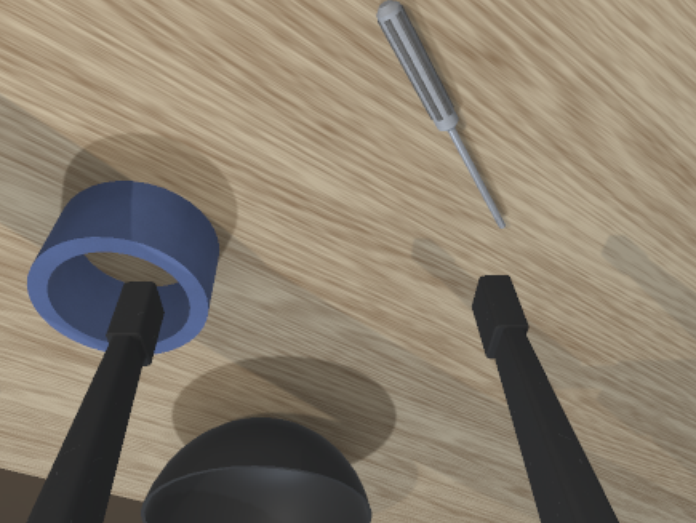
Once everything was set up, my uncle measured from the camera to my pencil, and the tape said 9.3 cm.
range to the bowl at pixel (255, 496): 53.4 cm.
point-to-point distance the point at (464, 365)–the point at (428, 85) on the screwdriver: 25 cm.
